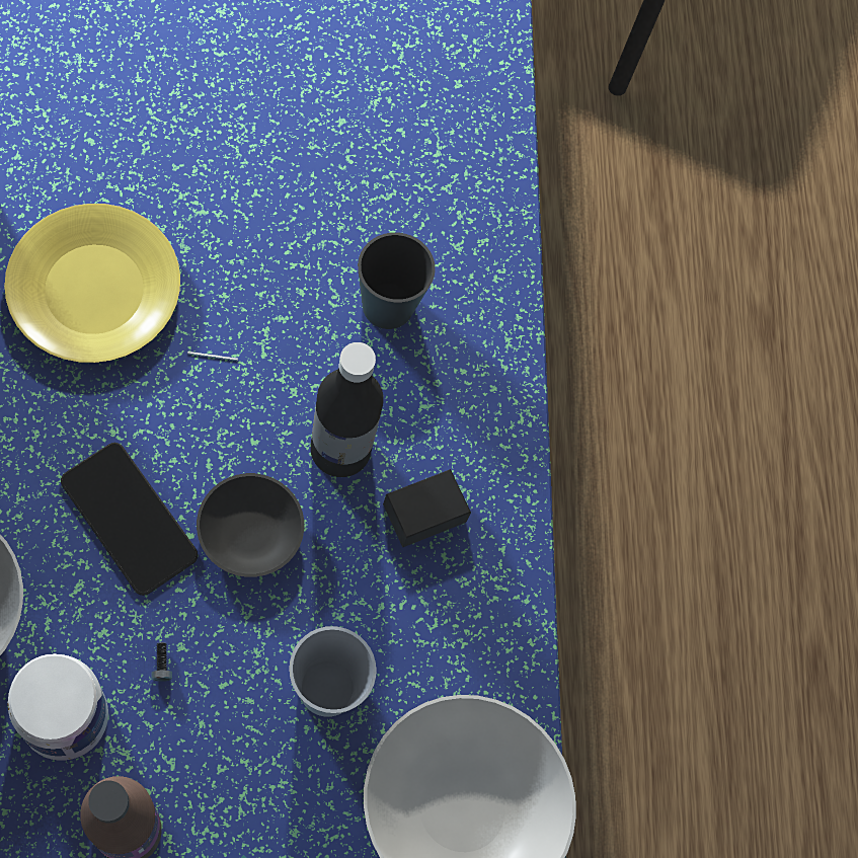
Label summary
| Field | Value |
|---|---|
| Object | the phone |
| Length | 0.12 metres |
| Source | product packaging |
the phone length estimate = 0.12 metres
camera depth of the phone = 1.23 metres
